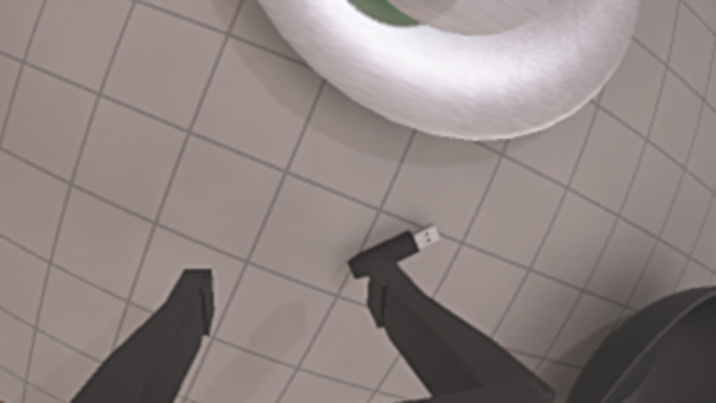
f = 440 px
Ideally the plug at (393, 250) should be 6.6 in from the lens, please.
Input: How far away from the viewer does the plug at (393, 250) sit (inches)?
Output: 8.4 in
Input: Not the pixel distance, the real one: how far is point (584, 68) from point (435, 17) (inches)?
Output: 3.4 in
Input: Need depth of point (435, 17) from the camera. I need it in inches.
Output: 7.8 in
